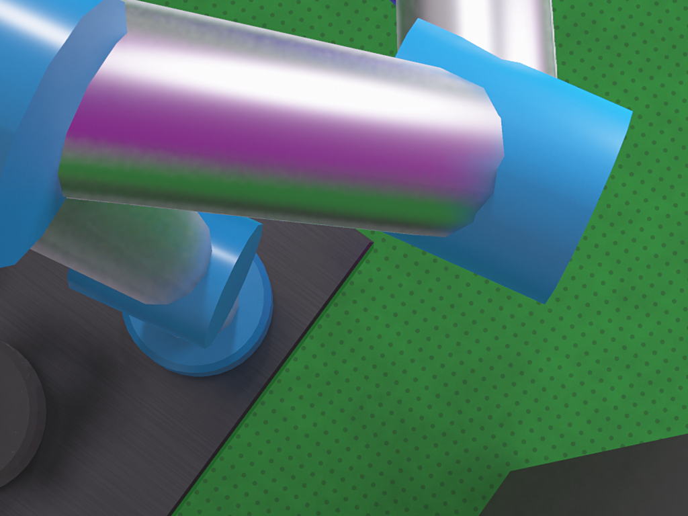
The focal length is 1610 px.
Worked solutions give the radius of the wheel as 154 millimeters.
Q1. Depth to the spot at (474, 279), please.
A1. around 1936 millimeters

